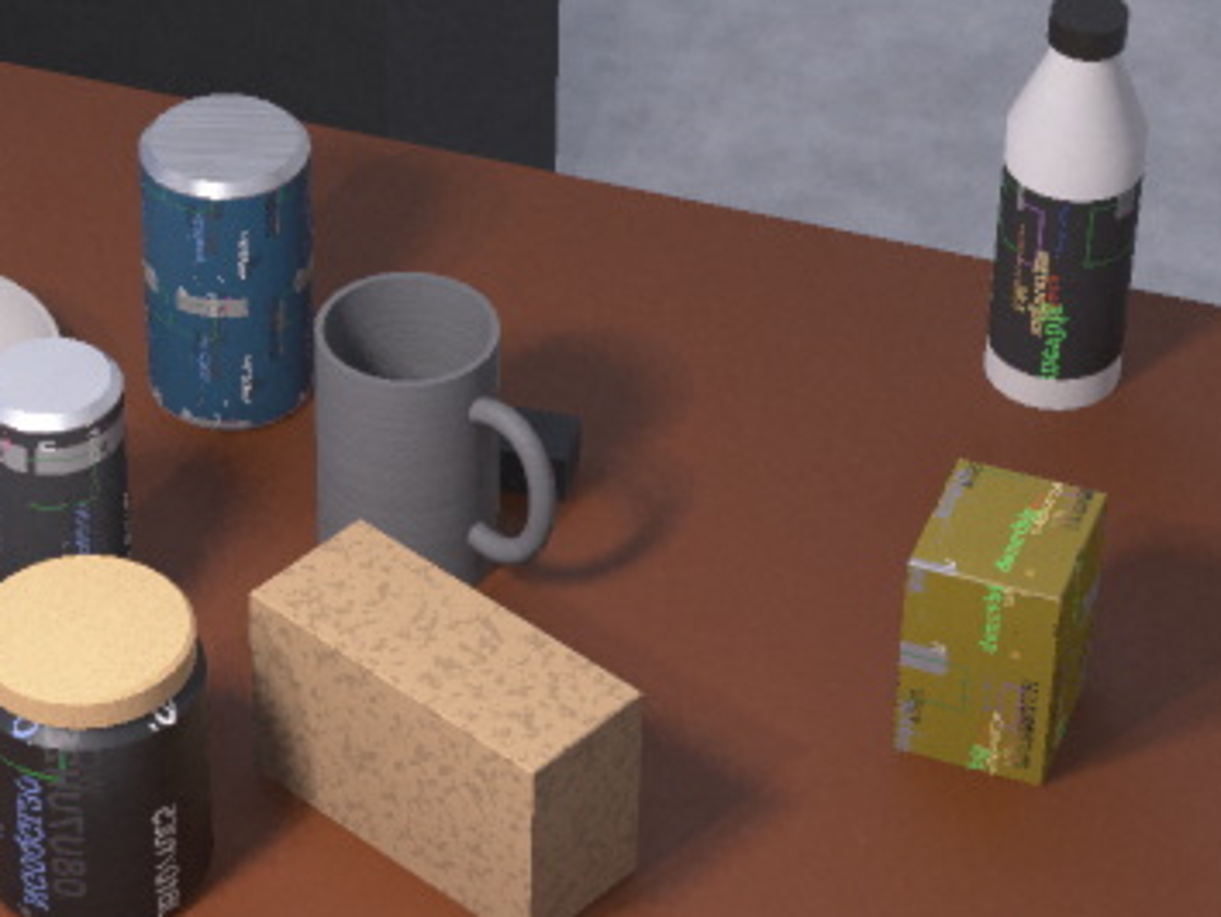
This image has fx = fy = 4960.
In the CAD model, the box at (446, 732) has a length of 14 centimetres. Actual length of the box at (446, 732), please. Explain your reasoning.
True size ≈ 14.0 cm (your figure)
There's nothing to calculate: the length is 14.0 cm.
